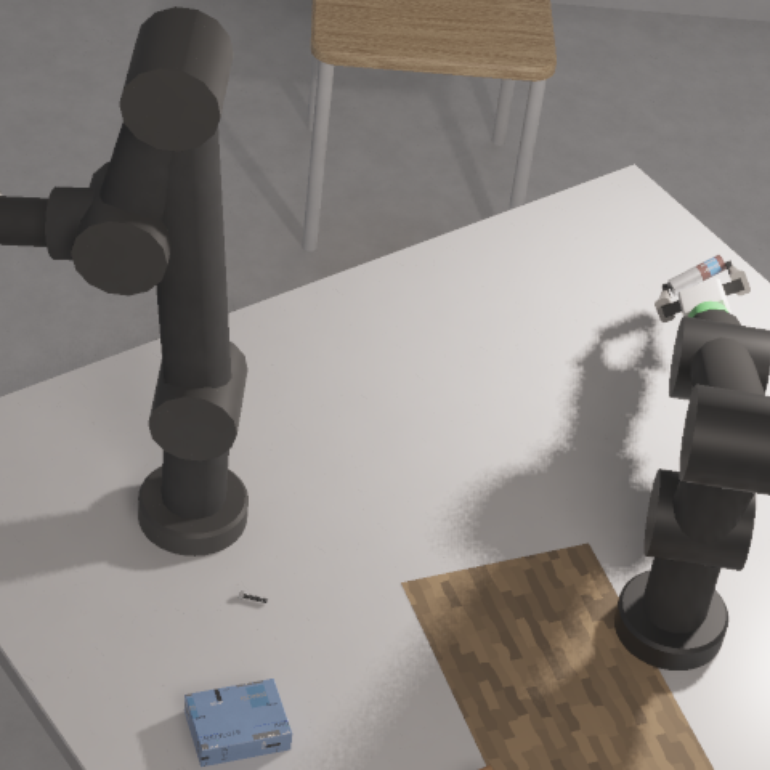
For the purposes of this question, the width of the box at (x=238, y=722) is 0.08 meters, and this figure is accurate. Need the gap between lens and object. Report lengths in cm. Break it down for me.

Real size: about 8.0 cm (your figure)
Edges: (191, 731), (284, 713)
Size in the image = sqrt((284 - 191)^2 + (731 - 713)^2) = 95 px
Focal length: about 2160 px
Distance = focal length * real size / size in the image = 2160 * 8.0 / 95 = 181.9 cm
